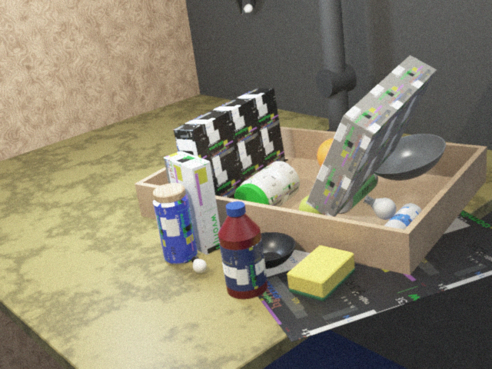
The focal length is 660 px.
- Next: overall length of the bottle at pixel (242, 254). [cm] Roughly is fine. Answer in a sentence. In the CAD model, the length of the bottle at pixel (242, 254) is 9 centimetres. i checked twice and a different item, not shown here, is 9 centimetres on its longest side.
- Along its longest axis, the bottle at pixel (242, 254) measures 9 centimetres.
